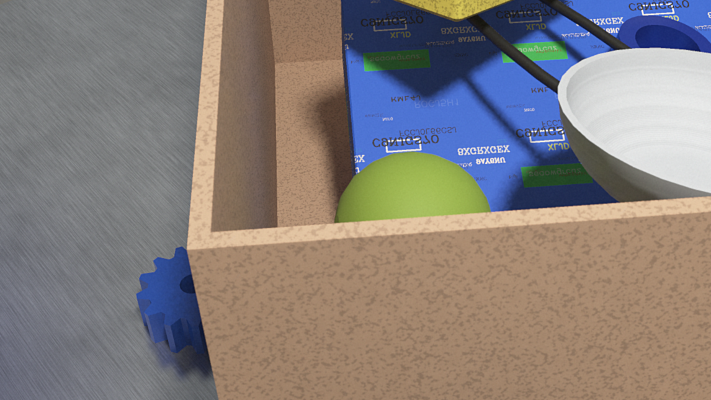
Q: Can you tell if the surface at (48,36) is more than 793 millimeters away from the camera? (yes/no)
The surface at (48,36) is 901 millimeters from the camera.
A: yes
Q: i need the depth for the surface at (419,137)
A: 593 millimeters
